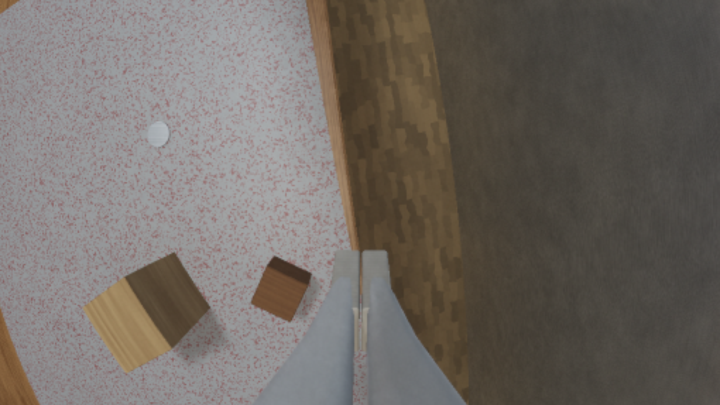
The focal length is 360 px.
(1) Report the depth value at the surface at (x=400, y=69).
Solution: 110.6 centimetres
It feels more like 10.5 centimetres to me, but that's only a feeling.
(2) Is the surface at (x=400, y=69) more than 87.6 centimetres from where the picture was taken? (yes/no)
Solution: yes
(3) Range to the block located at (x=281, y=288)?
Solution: 23.2 centimetres
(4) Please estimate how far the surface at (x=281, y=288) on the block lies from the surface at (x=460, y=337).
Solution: 113.4 centimetres
